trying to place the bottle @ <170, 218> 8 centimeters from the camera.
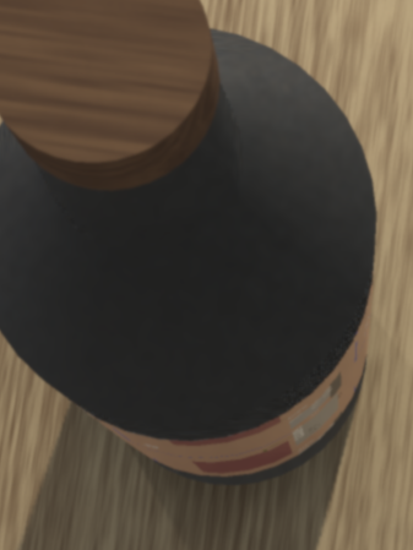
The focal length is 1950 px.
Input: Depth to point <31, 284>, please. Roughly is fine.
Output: 34 centimeters.
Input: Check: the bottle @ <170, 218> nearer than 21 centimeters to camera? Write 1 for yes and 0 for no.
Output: 0
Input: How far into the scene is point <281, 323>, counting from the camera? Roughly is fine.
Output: 34 centimeters.
